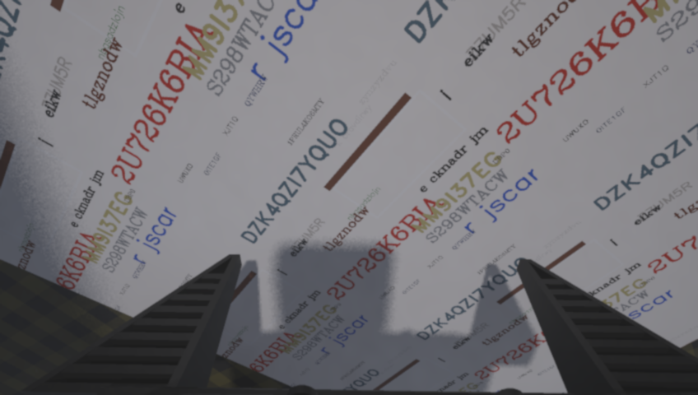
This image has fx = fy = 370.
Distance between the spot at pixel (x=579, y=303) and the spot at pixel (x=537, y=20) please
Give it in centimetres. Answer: Approximately 7.4 centimetres.
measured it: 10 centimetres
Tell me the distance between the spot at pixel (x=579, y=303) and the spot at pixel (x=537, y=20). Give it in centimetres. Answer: Straight line: 10 centimetres.
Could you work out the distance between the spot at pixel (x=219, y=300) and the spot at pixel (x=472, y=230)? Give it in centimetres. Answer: 11.7 centimetres
